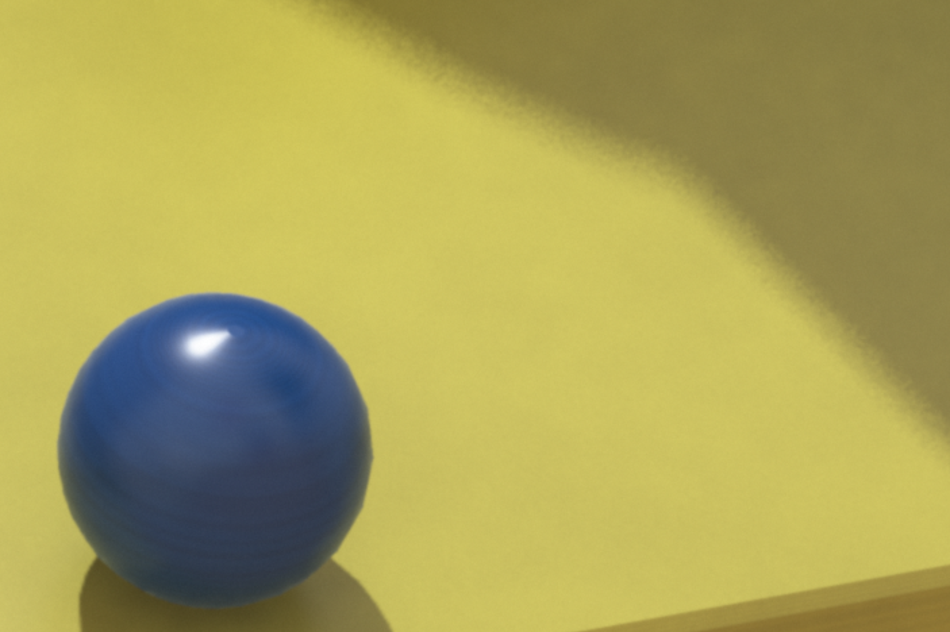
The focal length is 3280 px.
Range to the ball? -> roughly 15.5 inches
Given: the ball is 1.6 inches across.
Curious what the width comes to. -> 1.6 inches
